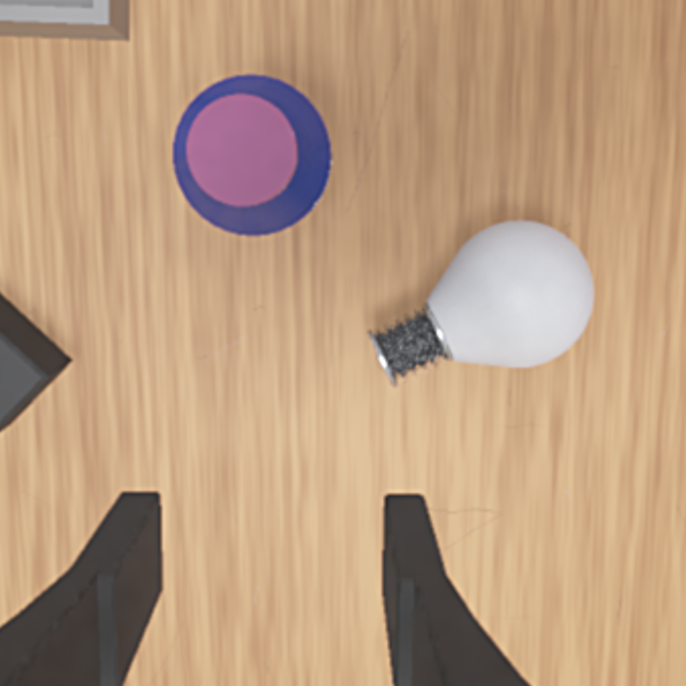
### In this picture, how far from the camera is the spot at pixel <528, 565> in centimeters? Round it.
around 41 cm

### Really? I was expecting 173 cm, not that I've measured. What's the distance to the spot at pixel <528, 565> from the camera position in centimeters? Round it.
around 41 cm

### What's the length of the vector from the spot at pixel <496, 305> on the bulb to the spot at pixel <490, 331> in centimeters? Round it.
around 1 cm

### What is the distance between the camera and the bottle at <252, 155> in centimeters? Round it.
around 25 cm

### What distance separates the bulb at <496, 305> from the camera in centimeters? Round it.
around 33 cm

